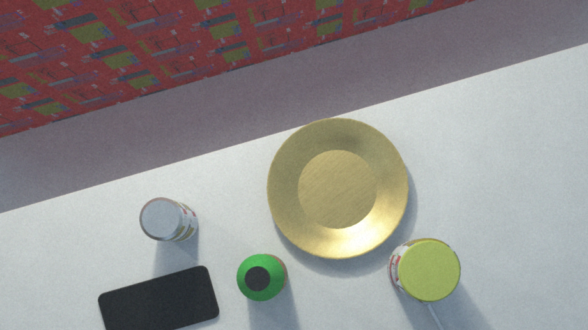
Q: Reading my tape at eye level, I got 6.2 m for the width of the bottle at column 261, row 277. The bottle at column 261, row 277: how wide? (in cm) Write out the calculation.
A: 6.2 m can't be right, so I'll go by the picture.
Distance from the camera ≈ 106.8 cm
Edge pixels: (236, 277), (287, 277)
Size in the image = 287 - 236 = 51 px
Focal length ≈ 870 px
Actual size = distance from the camera * size in the image / focal length = 106.8 * 51 / 870 = 6.3 cm
